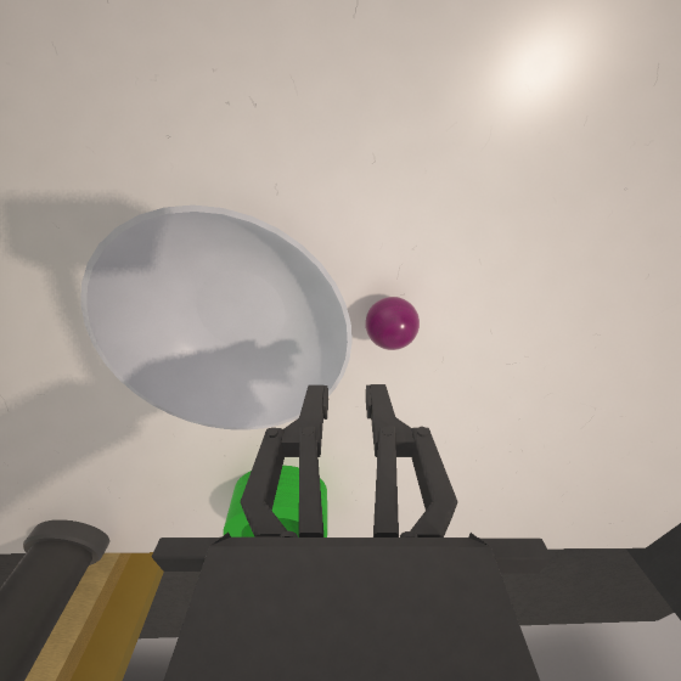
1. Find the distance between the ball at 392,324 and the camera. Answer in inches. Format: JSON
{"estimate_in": 7.9}
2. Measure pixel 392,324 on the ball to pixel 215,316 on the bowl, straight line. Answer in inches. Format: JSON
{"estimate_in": 5.3}
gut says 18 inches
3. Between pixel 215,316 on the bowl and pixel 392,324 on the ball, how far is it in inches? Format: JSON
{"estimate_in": 5.3}
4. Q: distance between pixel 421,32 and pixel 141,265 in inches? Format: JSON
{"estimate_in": 8}
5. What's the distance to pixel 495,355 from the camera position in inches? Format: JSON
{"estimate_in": 10.4}
